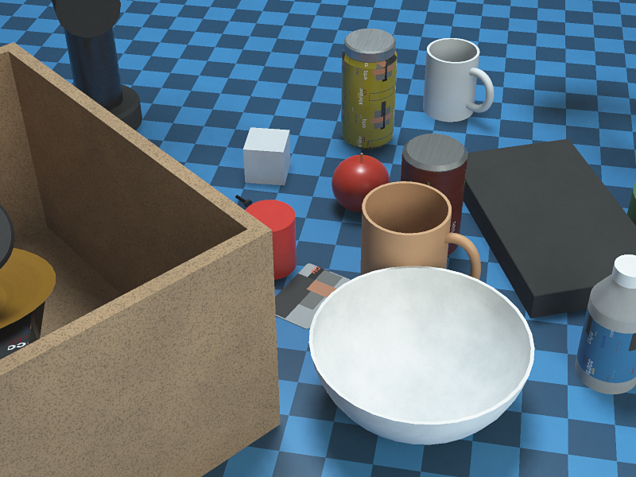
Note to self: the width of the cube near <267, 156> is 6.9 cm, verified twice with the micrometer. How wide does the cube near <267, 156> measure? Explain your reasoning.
Physical size = 6.9 cm (from the question)
Answer: 6.9 cm
